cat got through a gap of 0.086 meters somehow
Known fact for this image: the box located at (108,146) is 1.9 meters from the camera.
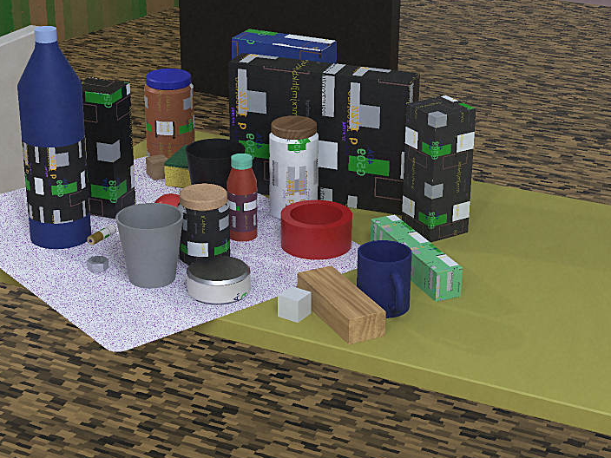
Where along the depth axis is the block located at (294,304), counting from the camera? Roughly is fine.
The camera is 1.6 meters from the block located at (294,304).

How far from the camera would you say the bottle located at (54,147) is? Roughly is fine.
Depth: 1.8 meters.

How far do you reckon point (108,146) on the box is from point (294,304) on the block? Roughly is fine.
It comes to 0.4 meters.

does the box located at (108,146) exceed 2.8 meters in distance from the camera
No.

